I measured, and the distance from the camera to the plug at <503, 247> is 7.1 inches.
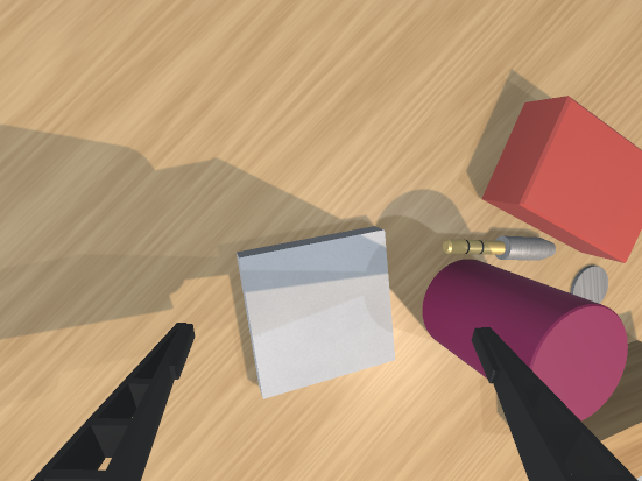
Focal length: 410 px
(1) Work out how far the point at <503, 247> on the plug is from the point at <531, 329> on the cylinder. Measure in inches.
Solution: 2.3 inches
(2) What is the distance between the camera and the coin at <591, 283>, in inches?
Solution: 8.3 inches
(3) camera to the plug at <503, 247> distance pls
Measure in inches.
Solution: 7.1 inches
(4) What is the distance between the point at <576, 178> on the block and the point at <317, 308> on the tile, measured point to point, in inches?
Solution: 4.6 inches
